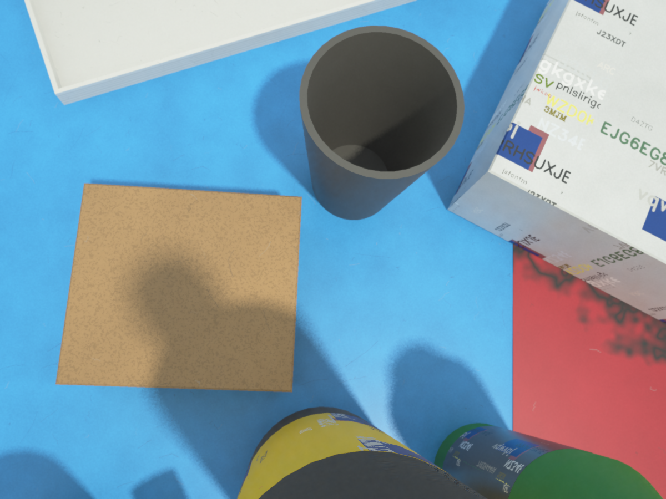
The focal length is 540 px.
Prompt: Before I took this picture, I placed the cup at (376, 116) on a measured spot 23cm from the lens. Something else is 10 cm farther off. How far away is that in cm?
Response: 33 cm

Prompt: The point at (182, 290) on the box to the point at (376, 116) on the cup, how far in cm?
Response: Approximately 10.8 cm

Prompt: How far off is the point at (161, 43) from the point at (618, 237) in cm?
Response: Approximately 21.8 cm

